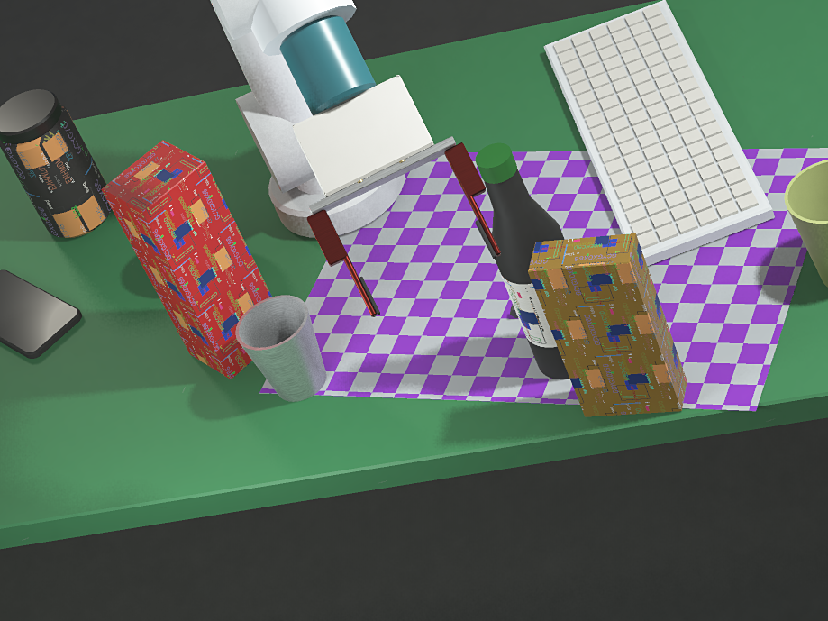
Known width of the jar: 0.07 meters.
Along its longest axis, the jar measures 0.15 meters.
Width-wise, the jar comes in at 0.07 meters.
